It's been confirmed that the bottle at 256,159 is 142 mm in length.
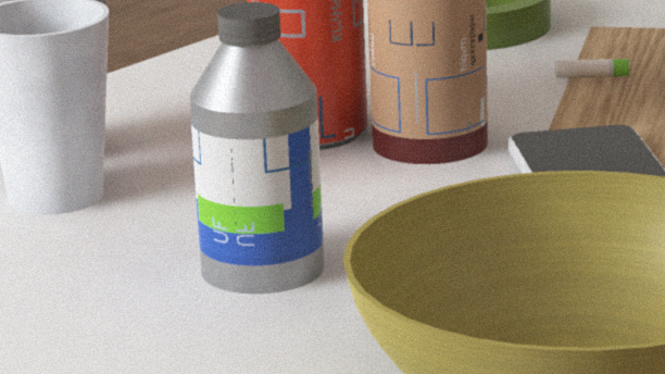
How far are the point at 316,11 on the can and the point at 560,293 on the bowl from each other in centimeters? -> 28.4 centimetres
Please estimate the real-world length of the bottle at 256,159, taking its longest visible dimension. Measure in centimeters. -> 14.2 centimetres
